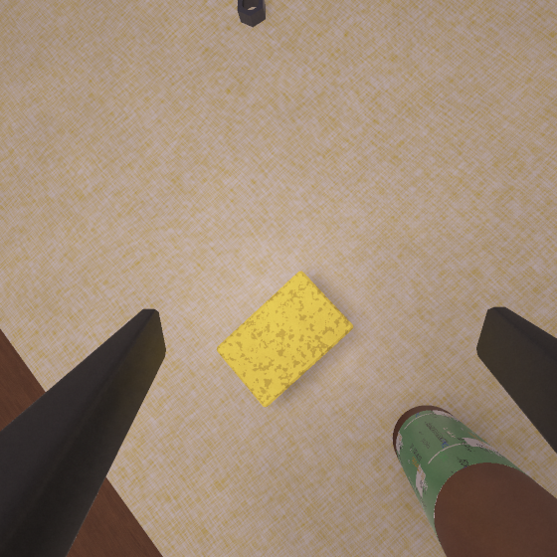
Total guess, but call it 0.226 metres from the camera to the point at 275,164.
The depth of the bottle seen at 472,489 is 0.159 metres.
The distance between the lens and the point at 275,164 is 0.326 metres.
